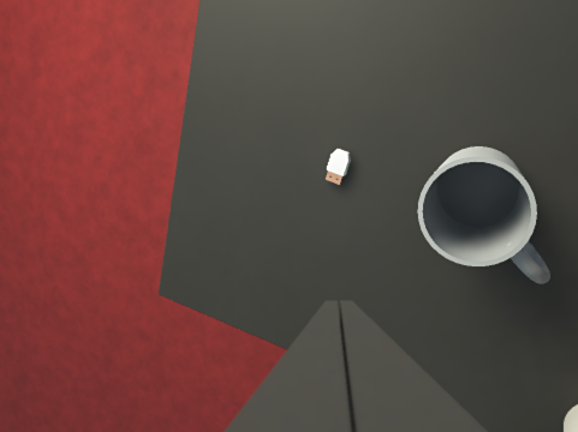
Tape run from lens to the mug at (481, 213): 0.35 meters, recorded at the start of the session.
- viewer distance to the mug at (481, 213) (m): 0.35
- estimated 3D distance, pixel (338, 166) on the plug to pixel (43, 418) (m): 2.3
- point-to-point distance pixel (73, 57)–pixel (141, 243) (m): 0.713
